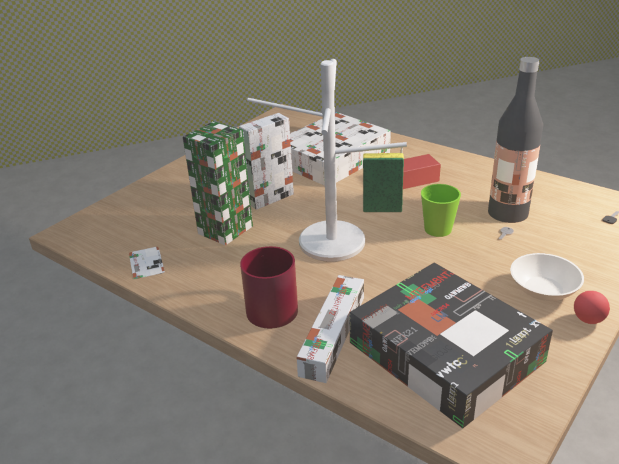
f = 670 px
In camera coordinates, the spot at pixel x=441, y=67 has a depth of 3.93 m.
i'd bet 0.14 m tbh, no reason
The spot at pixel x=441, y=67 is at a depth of 3.93 m.
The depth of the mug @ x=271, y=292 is 1 m.
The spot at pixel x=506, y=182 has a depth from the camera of 1.21 m.
